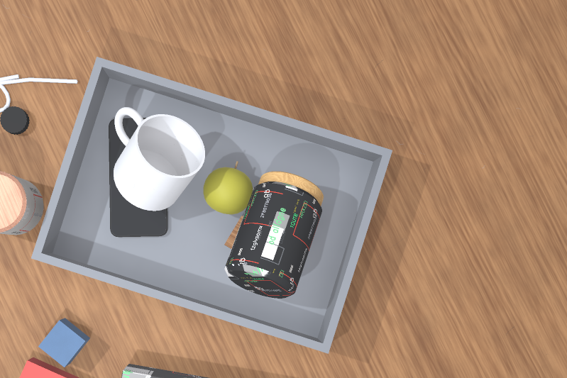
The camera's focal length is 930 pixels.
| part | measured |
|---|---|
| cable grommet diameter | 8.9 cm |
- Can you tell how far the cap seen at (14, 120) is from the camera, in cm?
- 118 cm
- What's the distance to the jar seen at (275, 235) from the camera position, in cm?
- 108.8 cm
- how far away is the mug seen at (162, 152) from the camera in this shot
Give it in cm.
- 118.2 cm
